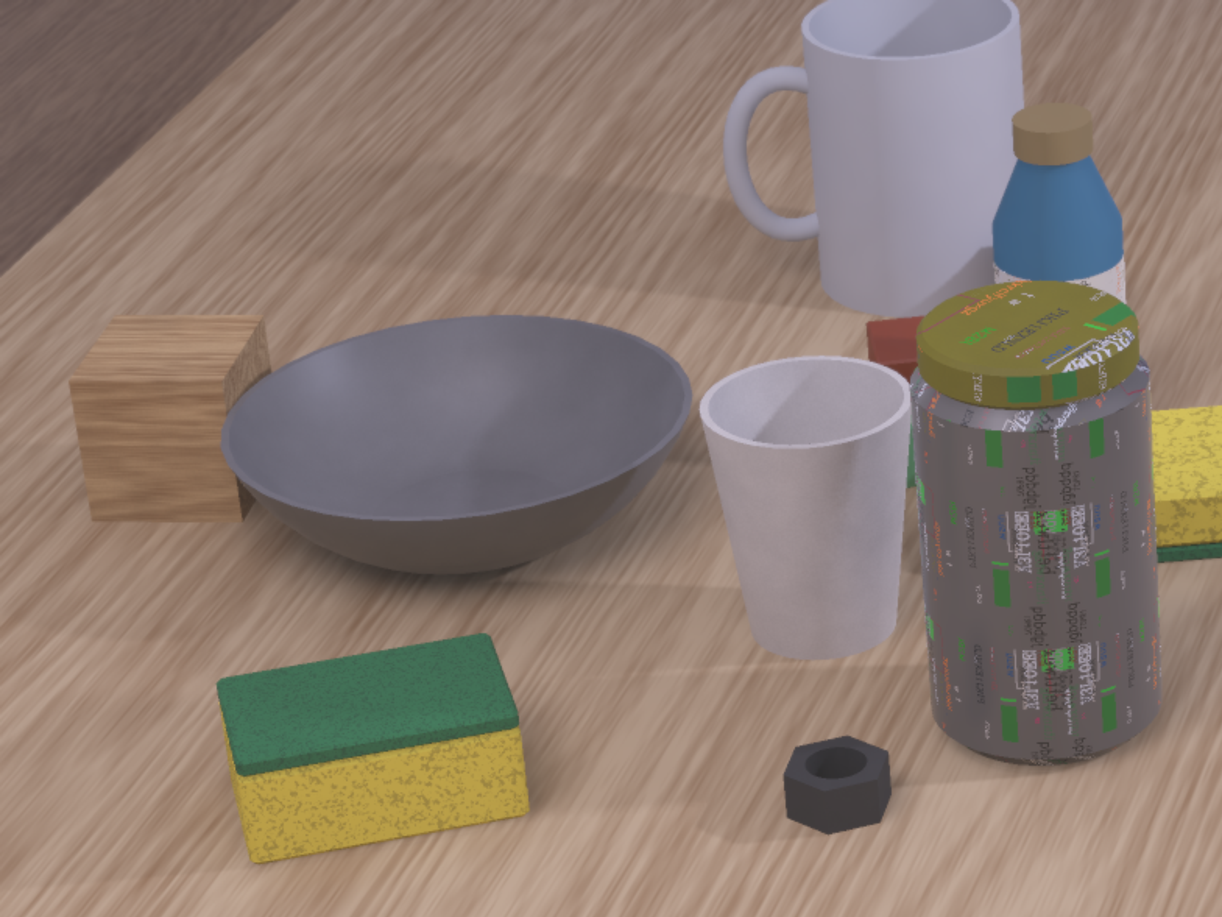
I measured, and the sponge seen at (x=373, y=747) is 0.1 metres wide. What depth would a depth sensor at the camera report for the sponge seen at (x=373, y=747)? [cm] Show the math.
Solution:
Real size = 10.0 cm (as stated)
Opposite edges: (229, 773), (518, 722)
Size in pixels = sqrt((518 - 229)**2 + (773 - 722)**2) = 293 px
Focal length ~ 4330 px
Distance from the camera = focal length * real size / size in pixels = 4330 * 10.0 / 293 = 147.8 cm
